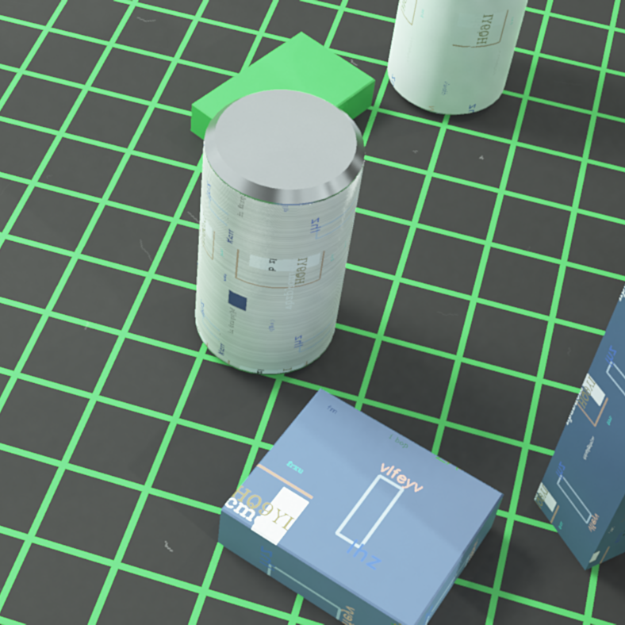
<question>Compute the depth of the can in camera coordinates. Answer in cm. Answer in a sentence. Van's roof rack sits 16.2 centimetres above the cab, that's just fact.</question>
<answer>The camera is 55.8 centimetres from the can.</answer>
